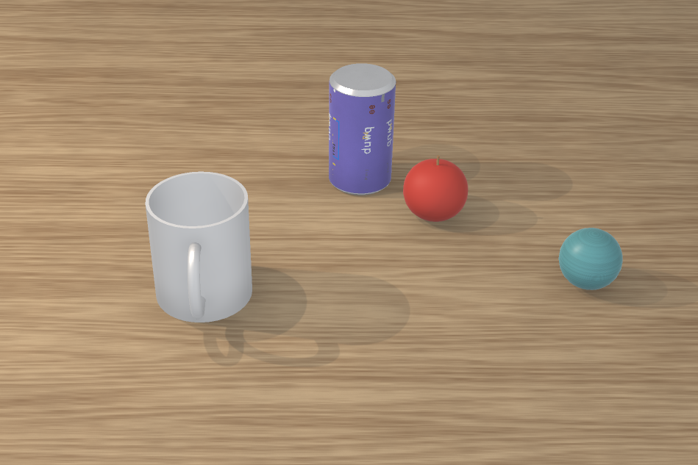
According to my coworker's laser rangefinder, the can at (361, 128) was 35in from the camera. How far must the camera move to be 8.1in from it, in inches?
That would be 26.9in.
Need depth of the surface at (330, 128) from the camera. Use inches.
Seen from the camera, the surface at (330, 128) lies at a depth of 35.9in.
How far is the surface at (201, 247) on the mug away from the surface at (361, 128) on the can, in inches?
Measured point to point, the surface at (201, 247) on the mug and the surface at (361, 128) on the can are 8.2in apart.
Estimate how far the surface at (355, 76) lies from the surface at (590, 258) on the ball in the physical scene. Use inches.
The direct distance between the surface at (590, 258) on the ball and the surface at (355, 76) works out to 10.1in.
